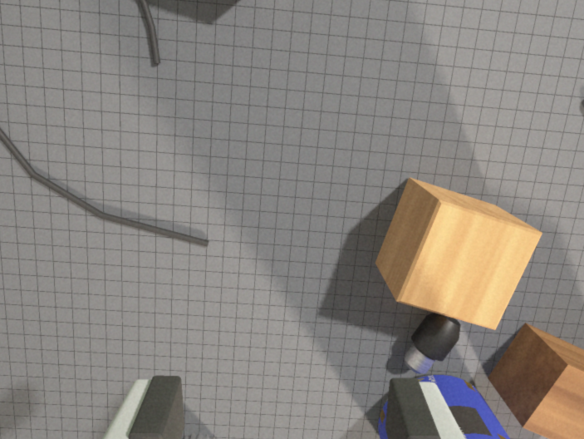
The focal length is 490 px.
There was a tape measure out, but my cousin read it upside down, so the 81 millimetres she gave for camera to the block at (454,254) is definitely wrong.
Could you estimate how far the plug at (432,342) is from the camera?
262 millimetres
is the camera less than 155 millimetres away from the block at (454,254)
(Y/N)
N
